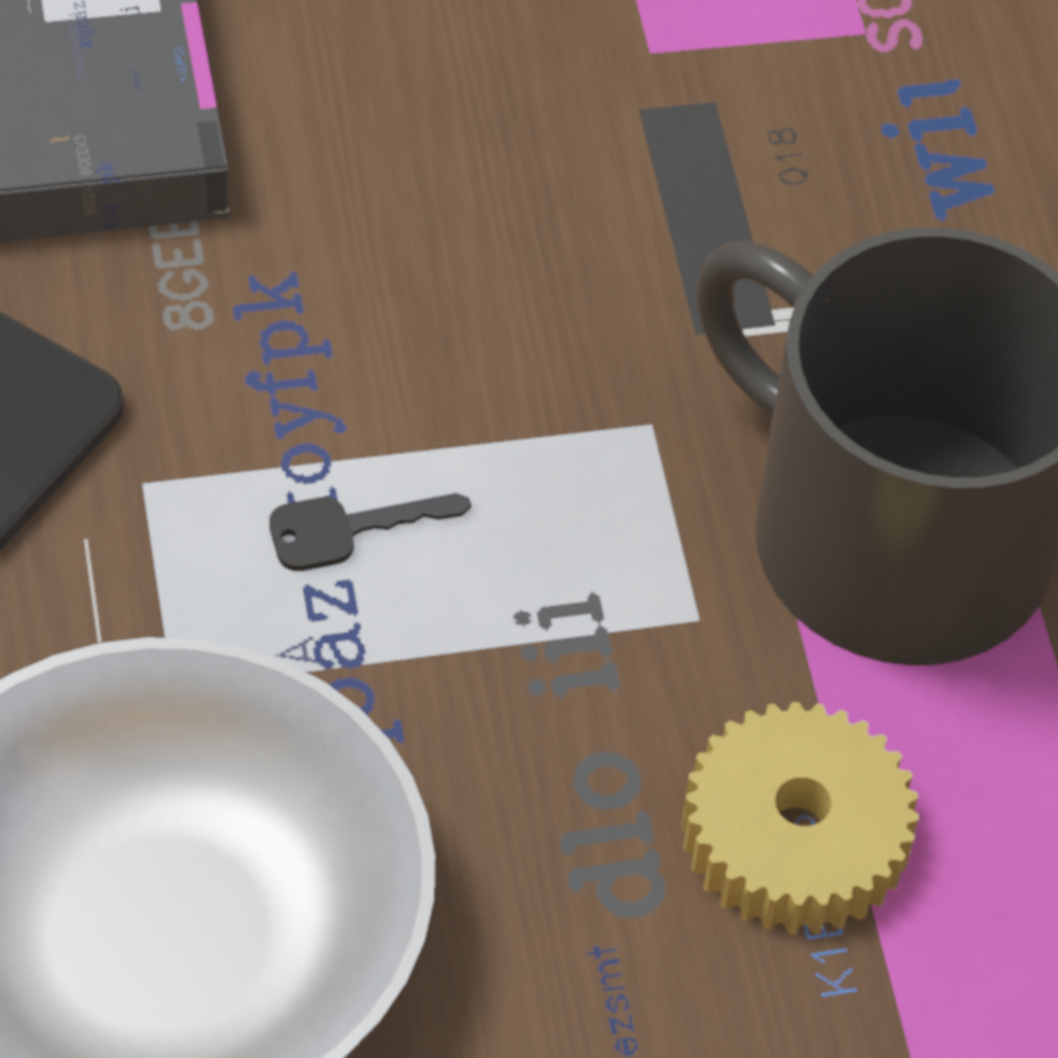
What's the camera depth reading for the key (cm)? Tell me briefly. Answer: The key has a depth from the camera of 94.7 cm.
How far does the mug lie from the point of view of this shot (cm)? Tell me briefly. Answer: Measured from the camera, the mug is 98.6 cm away.
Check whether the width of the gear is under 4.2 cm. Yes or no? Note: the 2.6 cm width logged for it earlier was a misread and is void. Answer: no
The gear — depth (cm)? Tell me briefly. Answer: The camera is separated from the gear by 89.6 cm.
